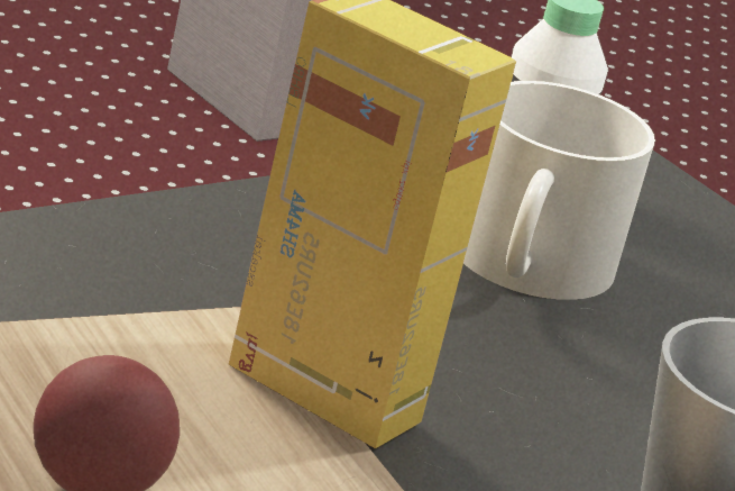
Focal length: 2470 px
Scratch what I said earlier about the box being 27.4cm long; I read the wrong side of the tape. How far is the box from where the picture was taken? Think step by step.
Real size: about 18.6 cm
Edges: (312, 412), (417, 14)
Size in pixels = sqrt((417 - 312)^2 + (412 - 14)^2) = 412 px
Depth = focal length * real size / size in pixels = 2470 * 18.6 / 412 = 111.5 cm
